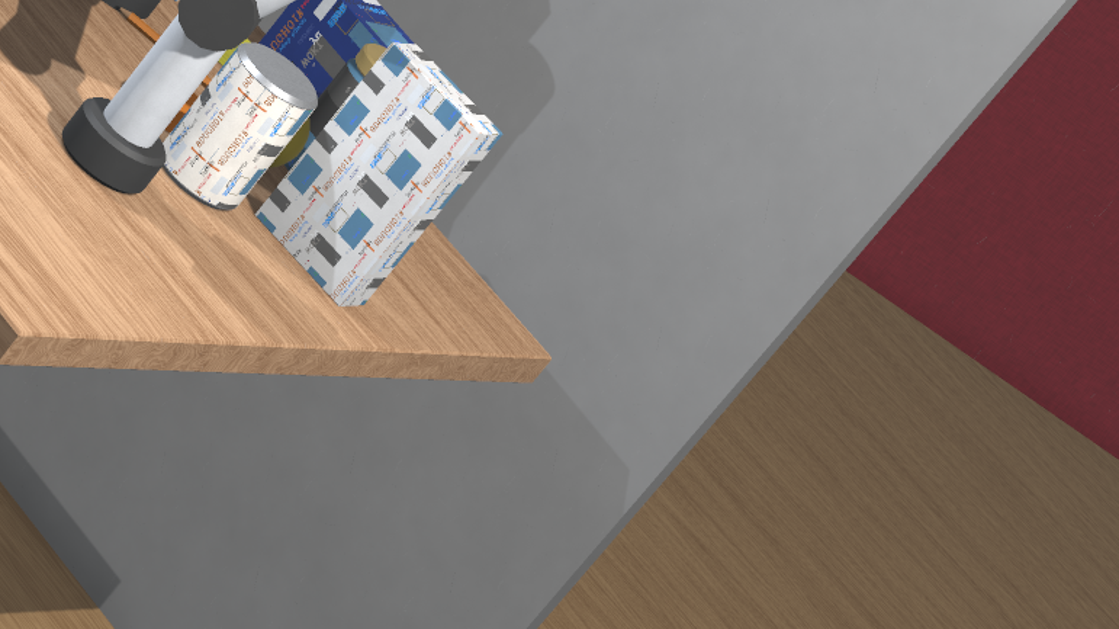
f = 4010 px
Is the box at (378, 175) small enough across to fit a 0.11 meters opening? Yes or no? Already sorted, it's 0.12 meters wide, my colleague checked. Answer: no
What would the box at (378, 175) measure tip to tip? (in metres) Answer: roughly 0.2 meters
